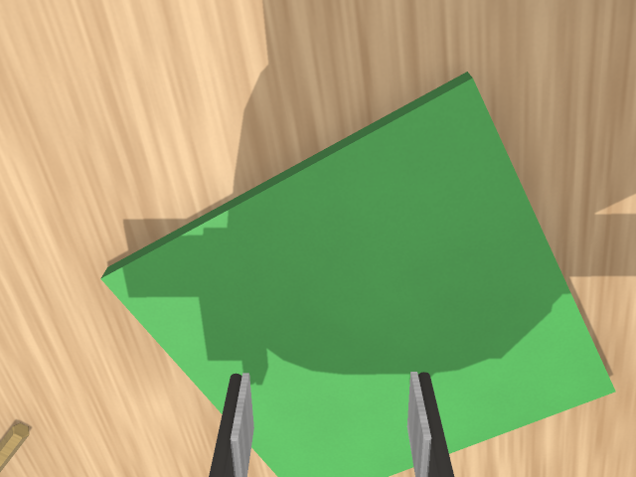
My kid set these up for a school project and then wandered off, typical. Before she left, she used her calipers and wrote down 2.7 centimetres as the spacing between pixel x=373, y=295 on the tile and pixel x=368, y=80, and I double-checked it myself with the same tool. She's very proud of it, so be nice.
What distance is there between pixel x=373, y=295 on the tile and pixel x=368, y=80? 2.7 centimetres
